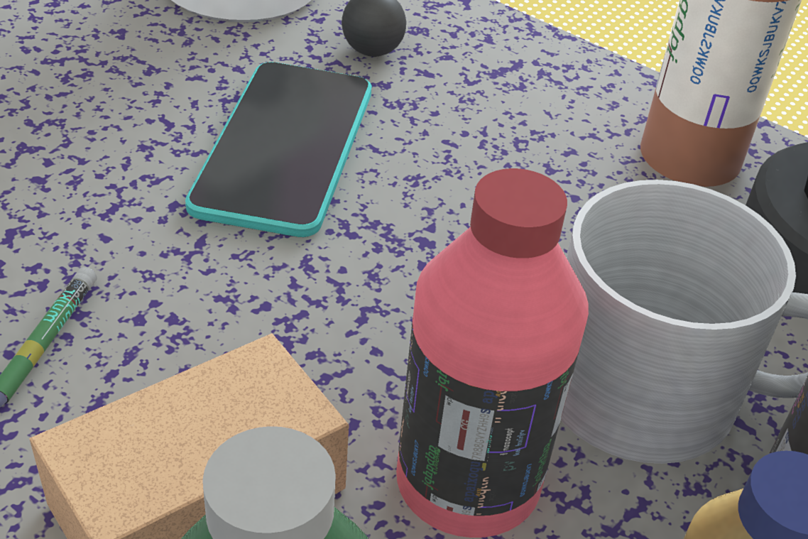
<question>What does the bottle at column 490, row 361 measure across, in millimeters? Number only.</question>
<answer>58</answer>
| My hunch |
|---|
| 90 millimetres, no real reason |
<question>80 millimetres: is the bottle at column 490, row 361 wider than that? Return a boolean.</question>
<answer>False</answer>
